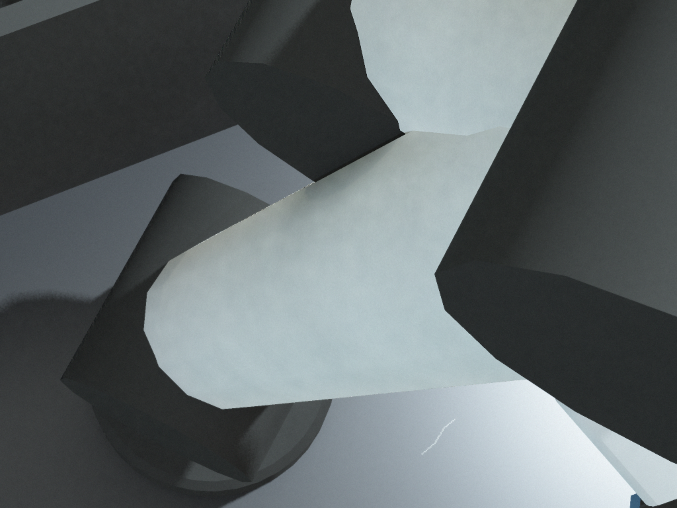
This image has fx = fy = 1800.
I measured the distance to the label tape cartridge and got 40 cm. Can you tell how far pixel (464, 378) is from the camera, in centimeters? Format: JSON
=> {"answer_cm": 41.3}
